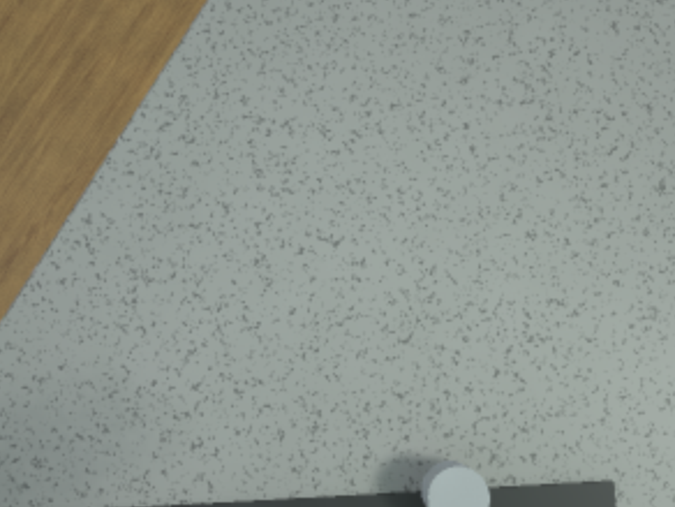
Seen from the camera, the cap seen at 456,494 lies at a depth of 20.2 cm.
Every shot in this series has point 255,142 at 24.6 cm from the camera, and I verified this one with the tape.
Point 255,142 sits 24.6 cm from the camera.
